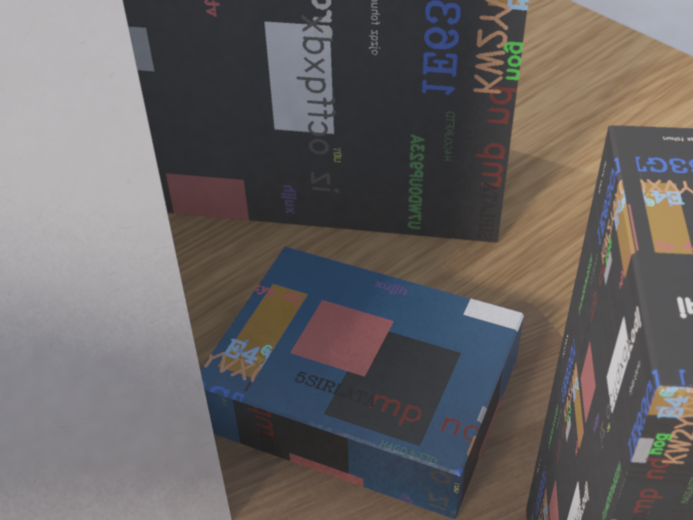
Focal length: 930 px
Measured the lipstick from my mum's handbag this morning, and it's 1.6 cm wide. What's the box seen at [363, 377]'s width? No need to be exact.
9 cm
